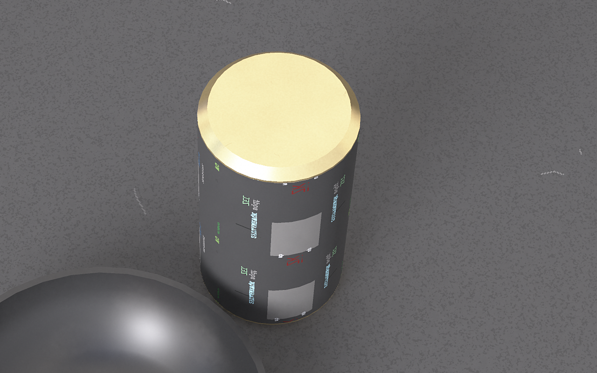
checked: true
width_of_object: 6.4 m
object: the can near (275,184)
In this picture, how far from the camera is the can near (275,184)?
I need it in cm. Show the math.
6.4 m can't be right, so I'll go by the picture.
True size ≈ 6.4 cm
Endpoints: (198, 189), (352, 186)
Size in the image = √((352 - 198)² + (189 - 186)²) = 154 px
Focal length ≈ 1540 px
Depth = focal length · true size / size in the image = 1540 · 6.4 / 154 = 64.0 cm
